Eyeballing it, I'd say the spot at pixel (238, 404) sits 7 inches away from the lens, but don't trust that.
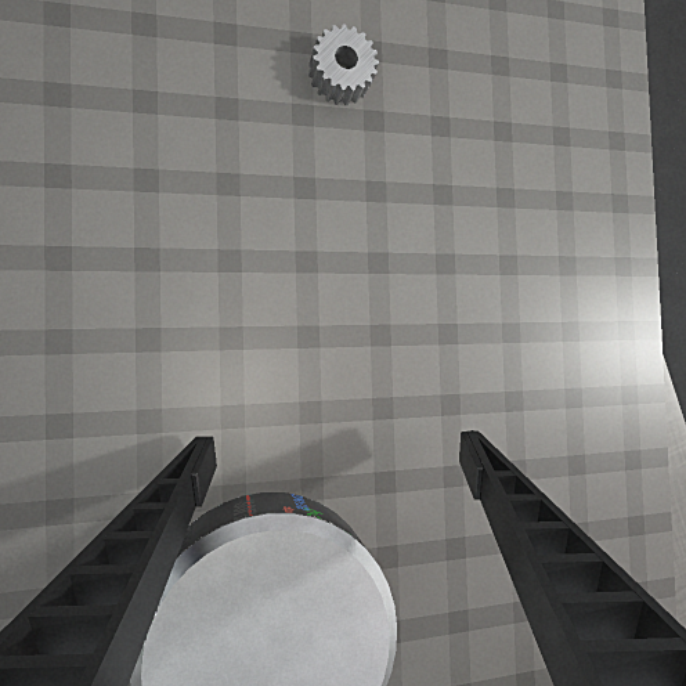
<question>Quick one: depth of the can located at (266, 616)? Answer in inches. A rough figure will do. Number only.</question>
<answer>6</answer>
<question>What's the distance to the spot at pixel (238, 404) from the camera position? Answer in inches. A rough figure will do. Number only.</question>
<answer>8</answer>
